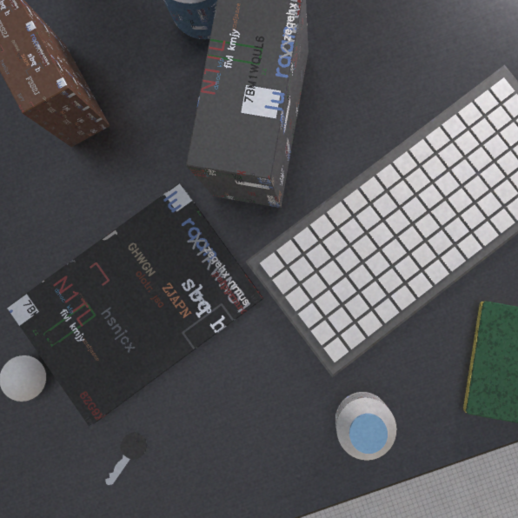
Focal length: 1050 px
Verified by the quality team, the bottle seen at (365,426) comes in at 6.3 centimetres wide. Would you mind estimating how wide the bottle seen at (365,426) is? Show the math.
Real size = 6.3 cm (from the question)
So the width is 6.3 cm.
